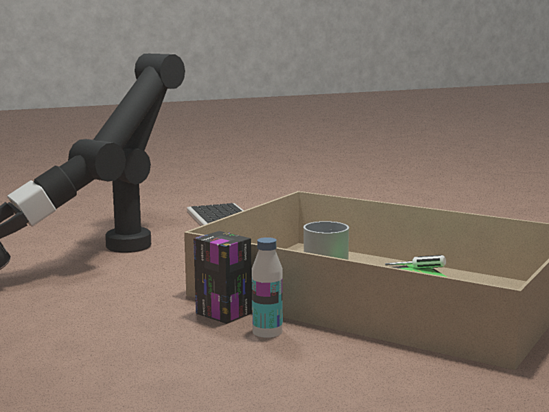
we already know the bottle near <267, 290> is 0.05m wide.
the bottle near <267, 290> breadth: 0.05m
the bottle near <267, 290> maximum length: 0.17m
